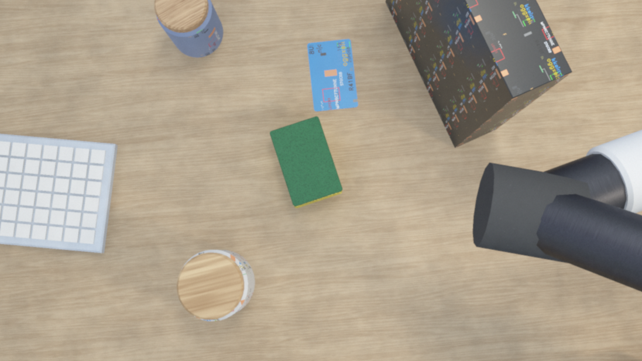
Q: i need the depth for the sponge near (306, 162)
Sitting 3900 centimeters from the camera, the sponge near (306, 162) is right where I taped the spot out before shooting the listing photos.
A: Roughly 85.2 centimeters. The 3900 centimeters figure must have the wrong number or unit.
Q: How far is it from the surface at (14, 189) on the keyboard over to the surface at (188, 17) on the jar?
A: approx 30 centimeters
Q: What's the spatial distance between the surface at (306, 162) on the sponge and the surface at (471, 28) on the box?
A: Approximately 28.9 centimeters.
